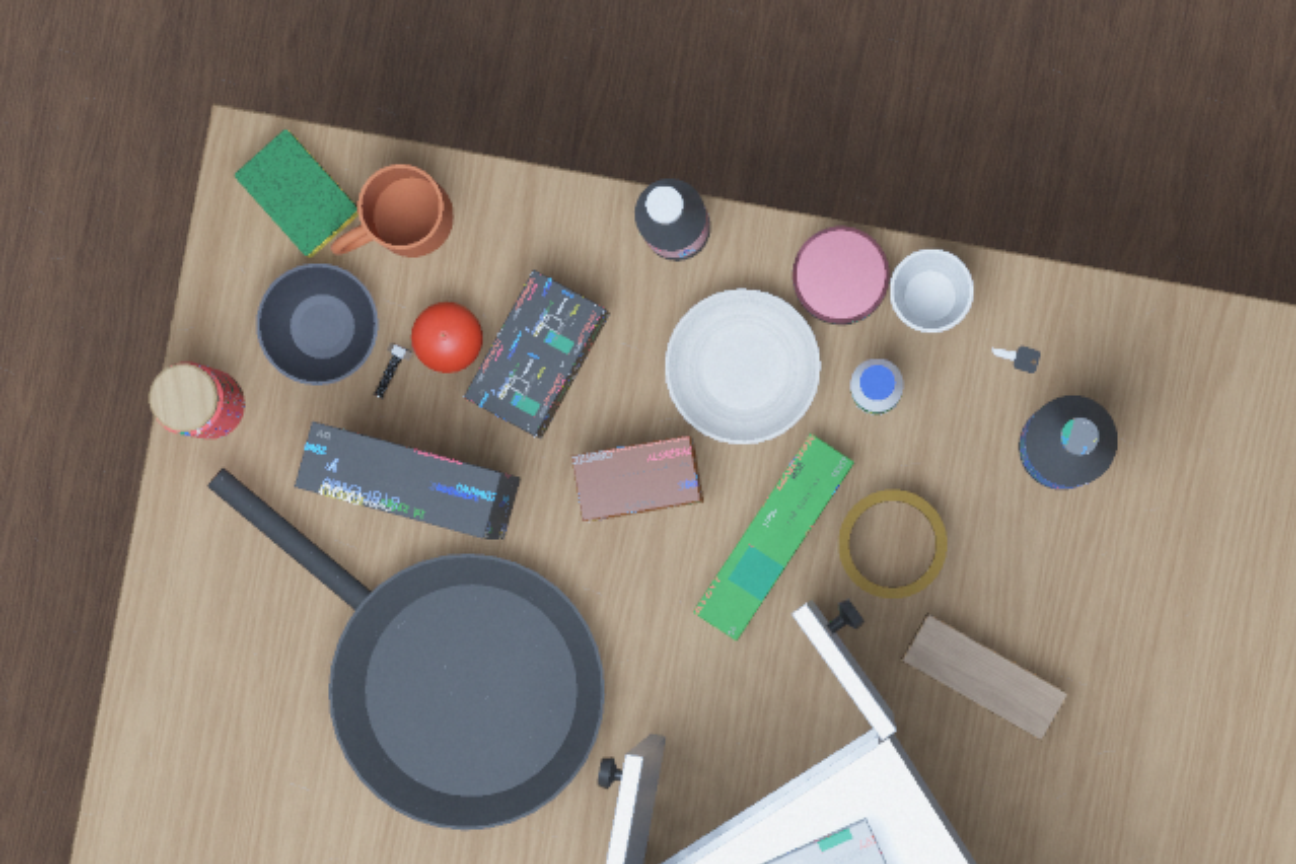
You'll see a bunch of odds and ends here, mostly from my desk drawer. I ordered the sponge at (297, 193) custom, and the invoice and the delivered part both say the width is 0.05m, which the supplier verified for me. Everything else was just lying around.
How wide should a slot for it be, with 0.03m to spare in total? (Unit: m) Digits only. 0.08
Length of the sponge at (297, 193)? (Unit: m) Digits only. 0.08
